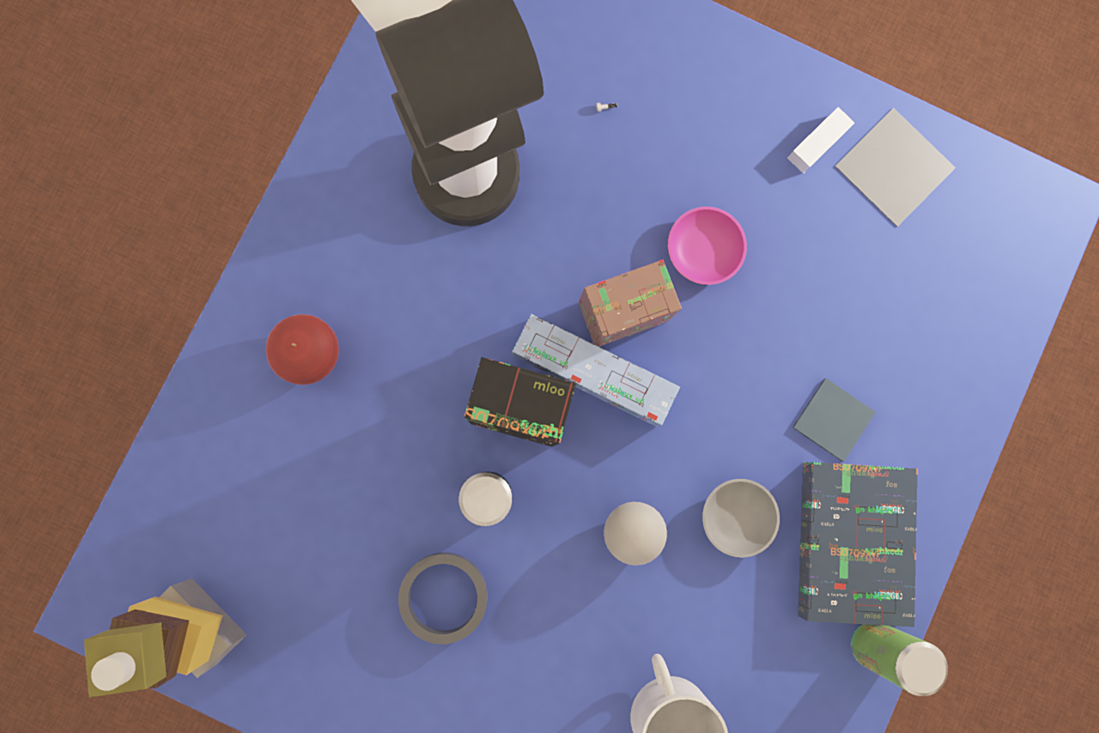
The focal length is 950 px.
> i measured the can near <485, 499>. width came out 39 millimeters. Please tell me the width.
39 millimeters.
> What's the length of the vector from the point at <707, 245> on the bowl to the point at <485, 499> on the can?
305 millimeters.
